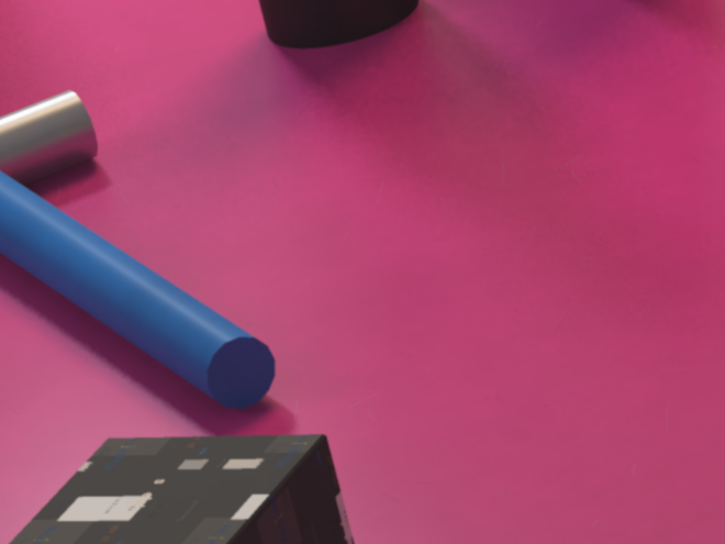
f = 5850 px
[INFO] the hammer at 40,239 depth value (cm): 205
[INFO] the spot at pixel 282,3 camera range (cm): 222
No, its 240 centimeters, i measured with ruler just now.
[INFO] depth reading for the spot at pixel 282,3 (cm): 240
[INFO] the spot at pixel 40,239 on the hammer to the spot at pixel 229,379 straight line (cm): 16
